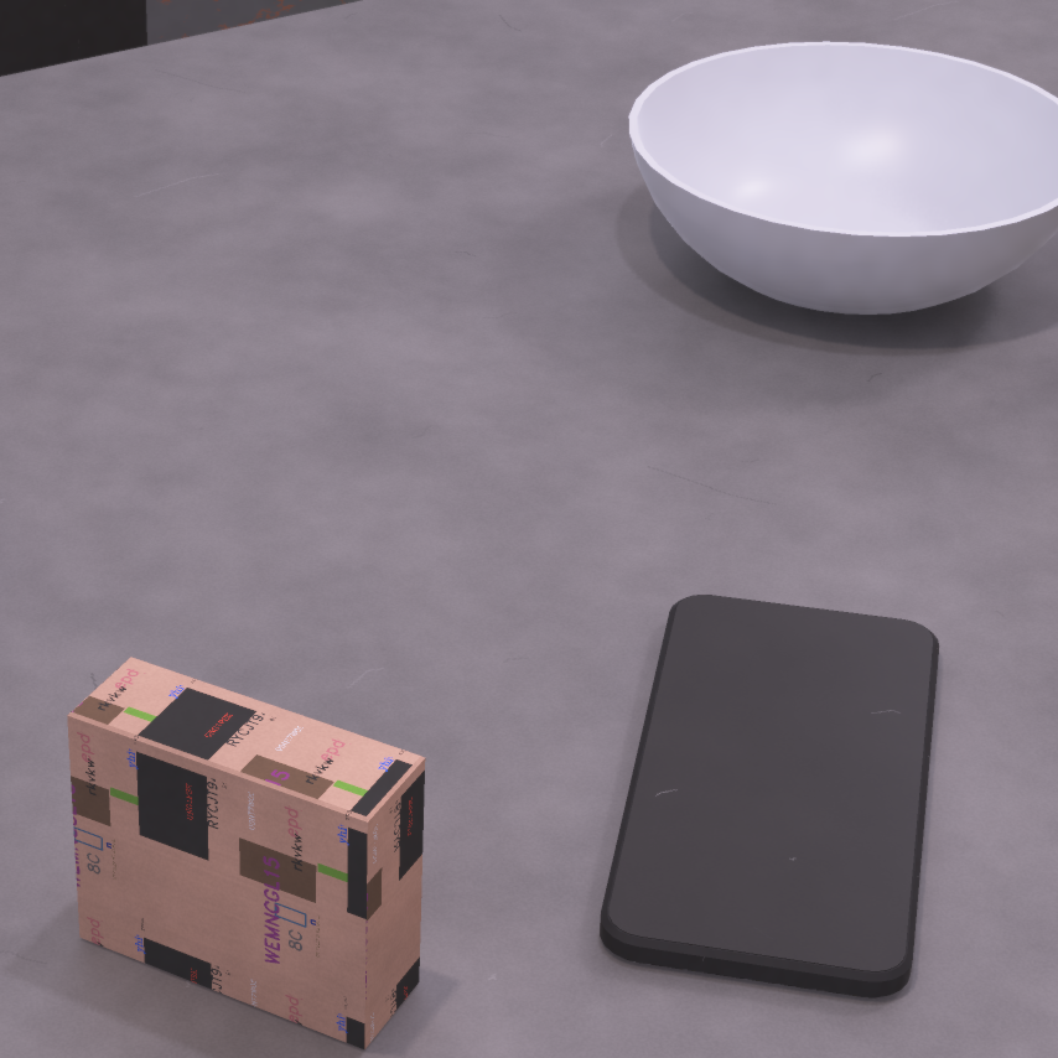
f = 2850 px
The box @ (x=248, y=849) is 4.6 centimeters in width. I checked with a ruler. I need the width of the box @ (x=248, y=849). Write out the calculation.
Real span = 4.6 cm (given)
Answer: 4.6 cm
